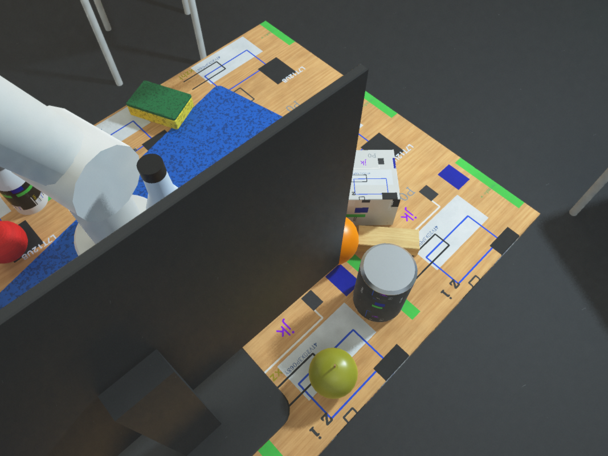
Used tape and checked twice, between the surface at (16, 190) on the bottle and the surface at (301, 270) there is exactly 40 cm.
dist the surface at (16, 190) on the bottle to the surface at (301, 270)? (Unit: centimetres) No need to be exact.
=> 40 cm.
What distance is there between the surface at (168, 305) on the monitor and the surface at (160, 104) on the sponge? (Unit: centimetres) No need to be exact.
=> Around 49 cm.
